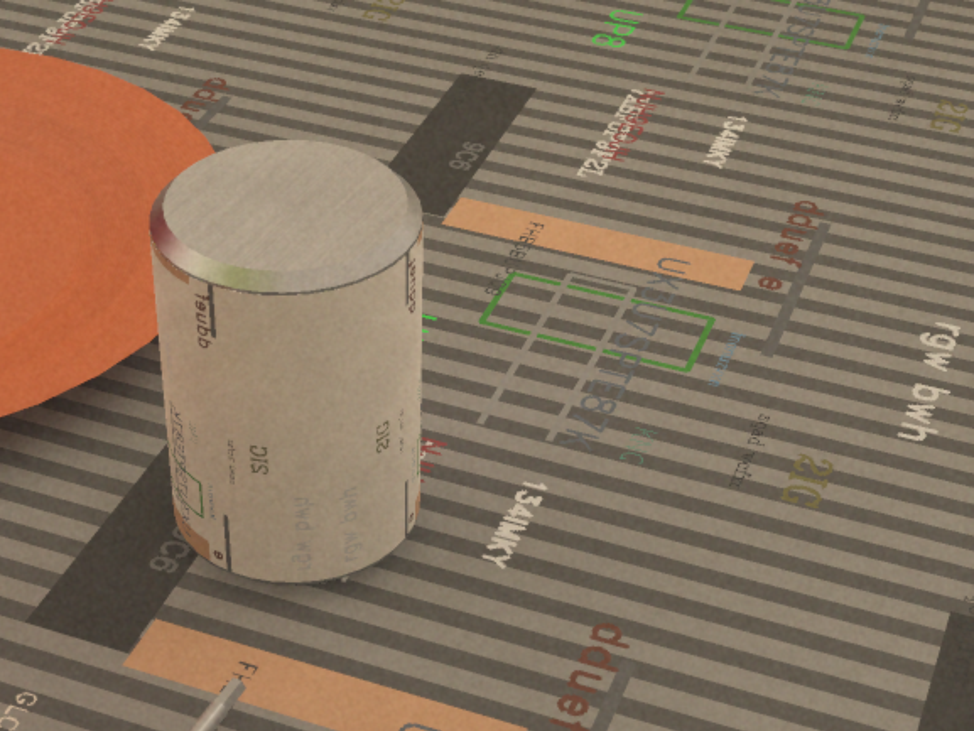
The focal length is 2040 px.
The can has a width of 7.2 cm.
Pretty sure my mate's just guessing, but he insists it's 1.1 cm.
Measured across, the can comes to 7.2 cm.
